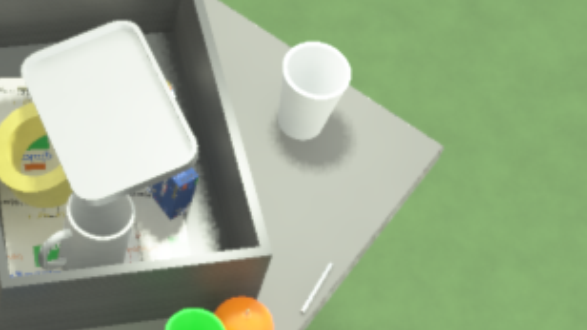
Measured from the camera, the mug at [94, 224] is 2.46 m away.
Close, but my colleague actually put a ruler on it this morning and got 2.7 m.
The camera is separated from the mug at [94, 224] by 2.7 m.
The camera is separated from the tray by 2.67 m.
